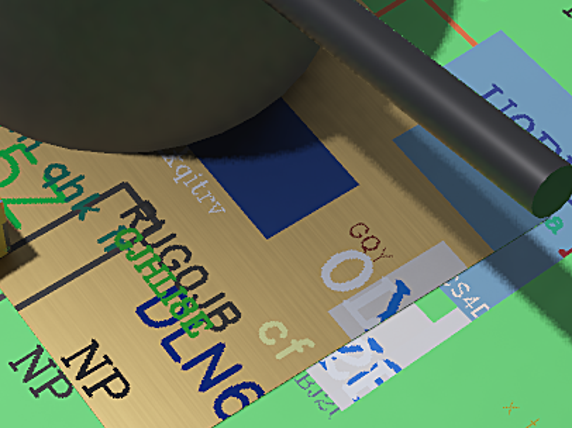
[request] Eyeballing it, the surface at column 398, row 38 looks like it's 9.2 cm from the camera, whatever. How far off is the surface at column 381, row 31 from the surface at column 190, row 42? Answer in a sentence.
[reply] The segment joining the surface at column 190, row 42 and the surface at column 381, row 31 has a length of 10 cm.
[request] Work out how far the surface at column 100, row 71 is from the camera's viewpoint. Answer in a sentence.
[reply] Relative to the camera, the surface at column 100, row 71 sits at a depth of 82.3 cm.
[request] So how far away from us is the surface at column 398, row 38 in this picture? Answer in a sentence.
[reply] Measured from the camera, the surface at column 398, row 38 is 74.8 cm away.
